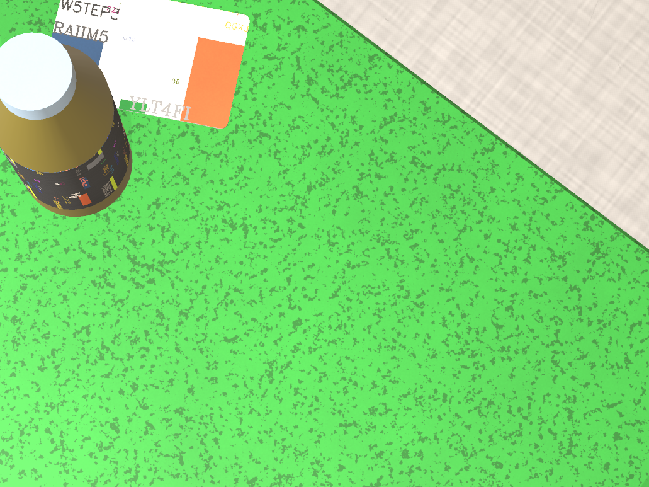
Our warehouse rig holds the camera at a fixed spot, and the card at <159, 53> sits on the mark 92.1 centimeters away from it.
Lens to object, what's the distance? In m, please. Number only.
0.921

